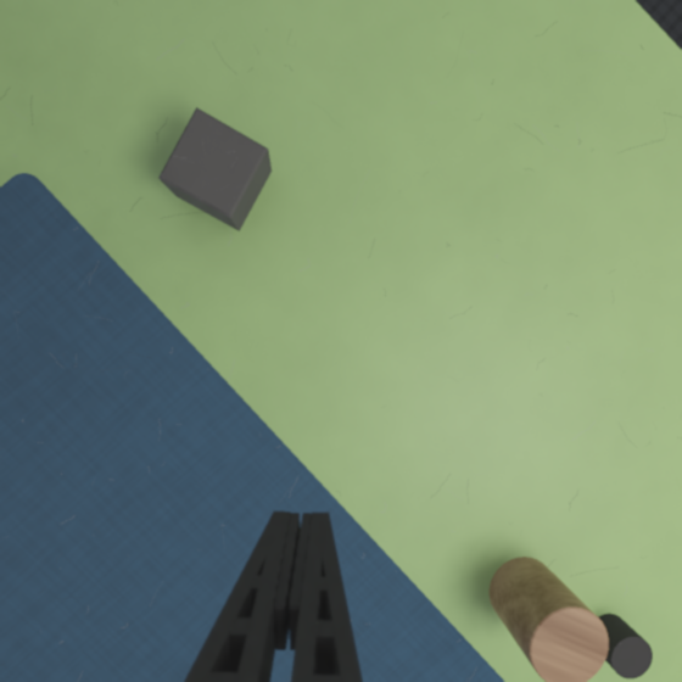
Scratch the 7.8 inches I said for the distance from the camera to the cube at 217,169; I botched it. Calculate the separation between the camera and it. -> 8.6 inches
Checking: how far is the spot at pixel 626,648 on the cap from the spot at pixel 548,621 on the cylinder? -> 3.1 inches
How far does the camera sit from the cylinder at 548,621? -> 9.1 inches
